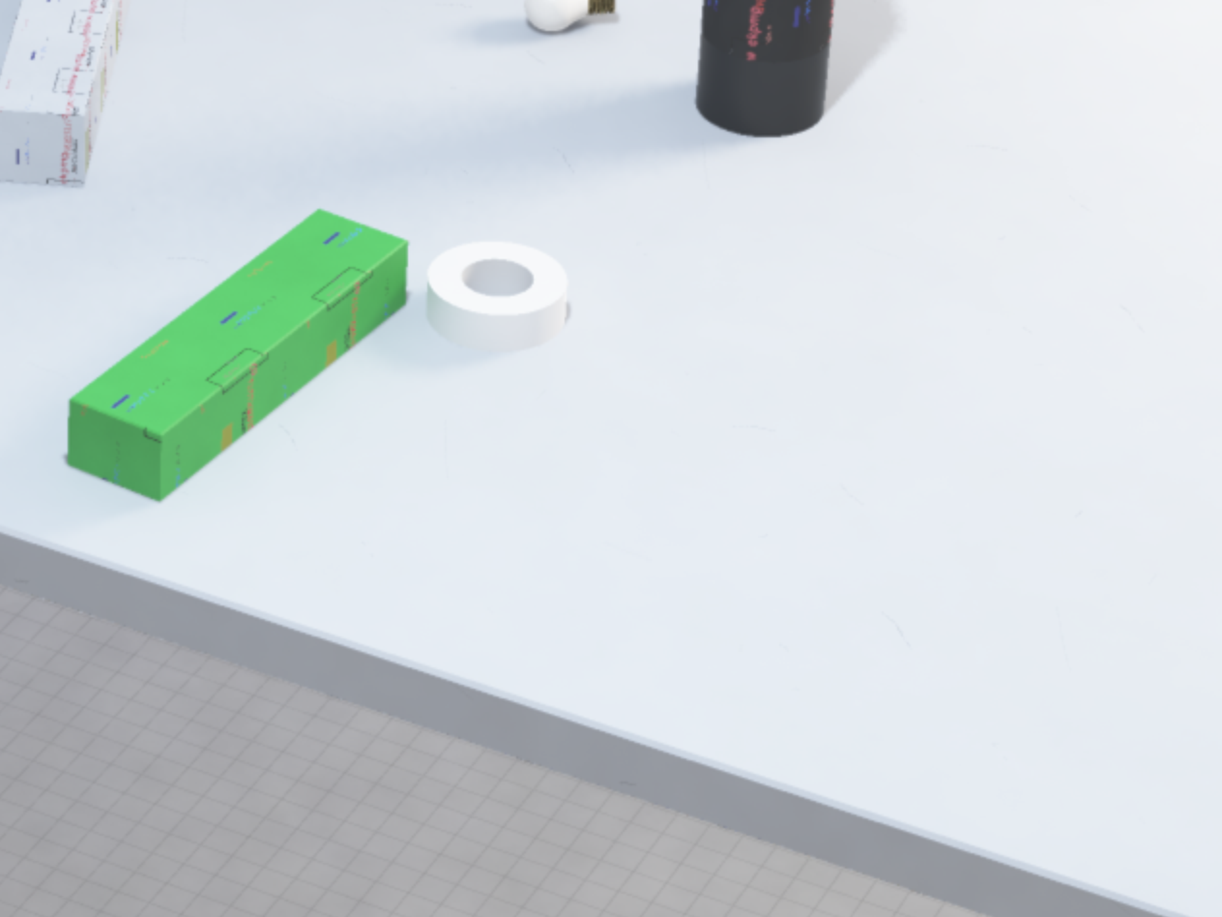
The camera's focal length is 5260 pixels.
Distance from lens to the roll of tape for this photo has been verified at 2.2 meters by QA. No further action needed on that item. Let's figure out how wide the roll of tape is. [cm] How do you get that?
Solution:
Distance from the camera ≈ 220.0 cm (as stated)
Opposite edges: (428, 296), (565, 296)
Size in pixels = 565 - 428 = 137 px
Actual size = distance from the camera · size in pixels / focal length = 220.0 · 137 / 5260 = 5.7 cm
